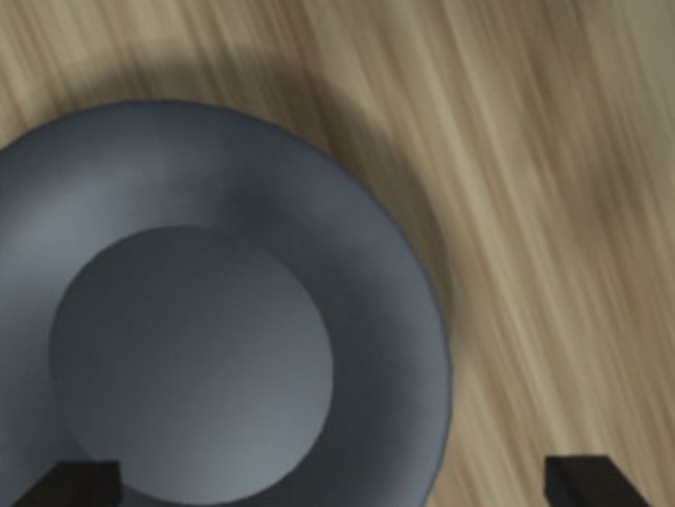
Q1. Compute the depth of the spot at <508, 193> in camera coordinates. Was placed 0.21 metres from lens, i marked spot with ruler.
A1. 0.21 metres

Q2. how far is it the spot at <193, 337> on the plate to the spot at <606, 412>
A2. 0.185 metres

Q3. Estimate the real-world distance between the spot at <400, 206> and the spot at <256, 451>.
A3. 0.128 metres

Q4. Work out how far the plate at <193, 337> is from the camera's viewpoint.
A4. 0.228 metres

